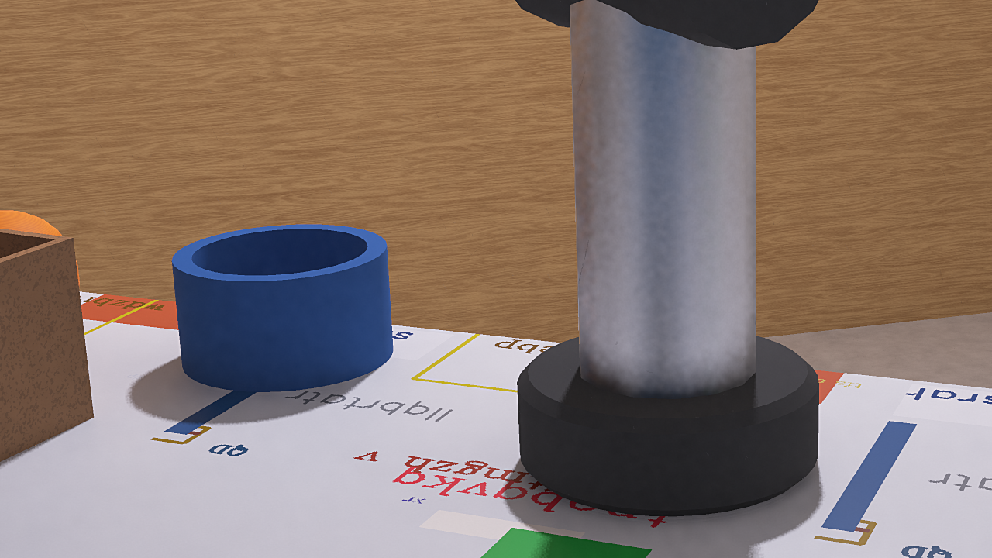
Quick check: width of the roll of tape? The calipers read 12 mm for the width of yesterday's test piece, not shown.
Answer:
90 mm
